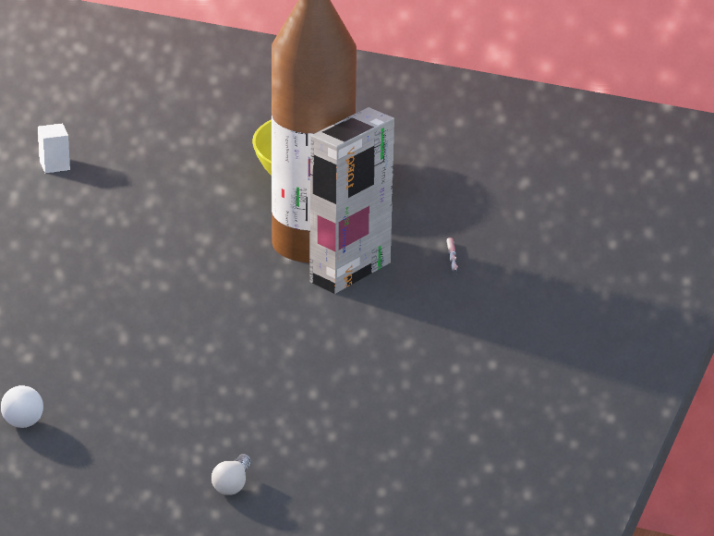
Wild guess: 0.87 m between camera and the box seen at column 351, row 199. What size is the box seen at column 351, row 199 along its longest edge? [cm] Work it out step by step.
Depth ≈ 251.1 cm
Edge pixels: (351, 284), (352, 116)
Size in the image = √((352 − 351)² + (284 − 116)²) = 168 px
Focal length ≈ 2410 px
Actual size = depth × size in the image ÷ focal length = 251.1 × 168 ÷ 2410 = 17.5 cm
